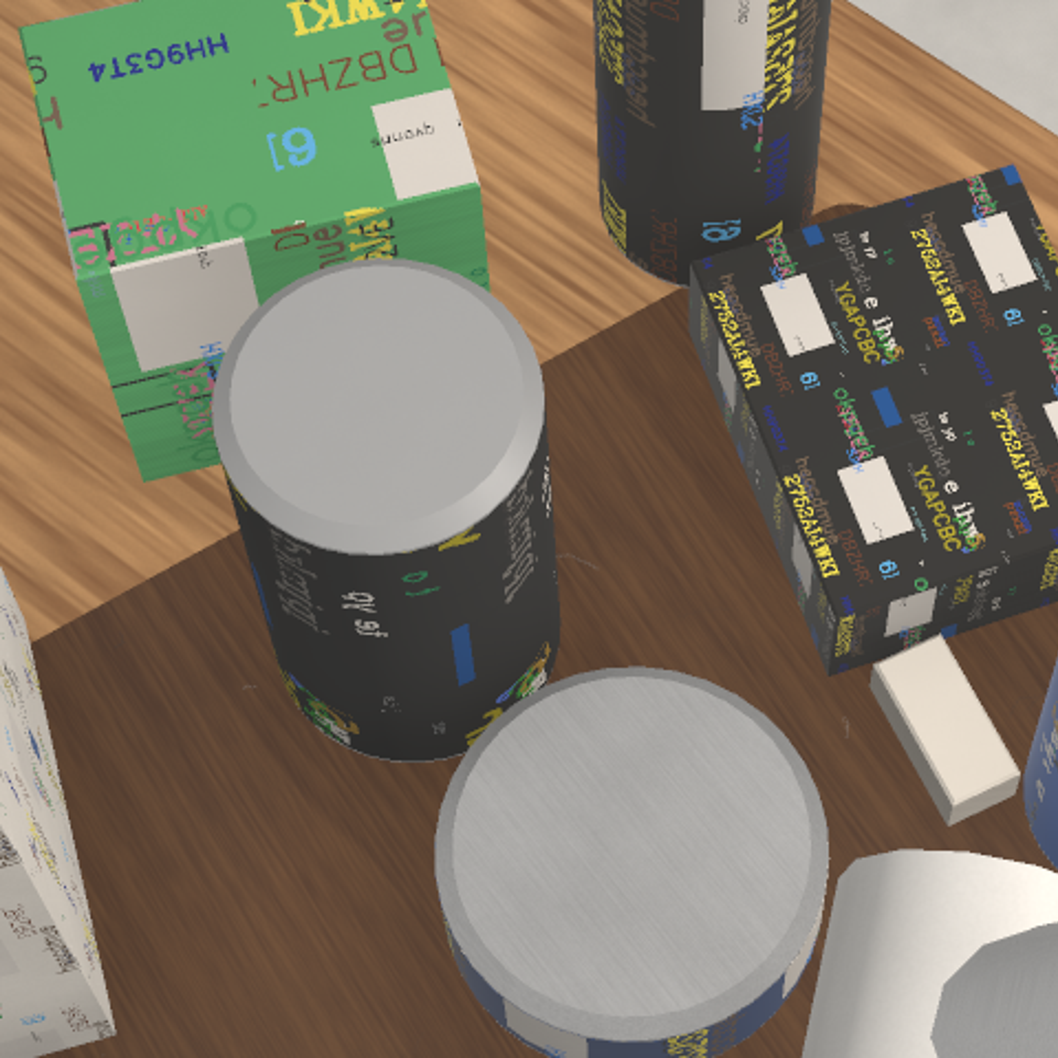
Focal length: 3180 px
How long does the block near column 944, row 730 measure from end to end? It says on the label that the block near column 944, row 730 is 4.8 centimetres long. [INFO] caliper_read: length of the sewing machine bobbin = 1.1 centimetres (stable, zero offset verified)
4.8 centimetres.
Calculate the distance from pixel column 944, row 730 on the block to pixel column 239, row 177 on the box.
24.2 centimetres.
